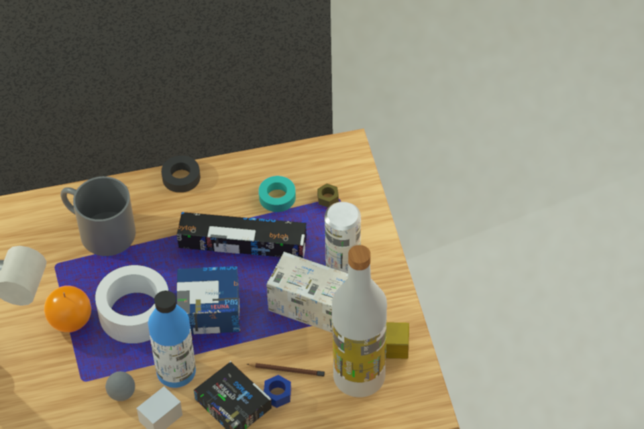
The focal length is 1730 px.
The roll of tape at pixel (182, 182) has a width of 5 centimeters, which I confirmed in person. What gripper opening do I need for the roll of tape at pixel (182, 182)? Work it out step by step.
True span = 5.0 cm (your figure)
There's nothing to calculate: the width is 5.0 cm.
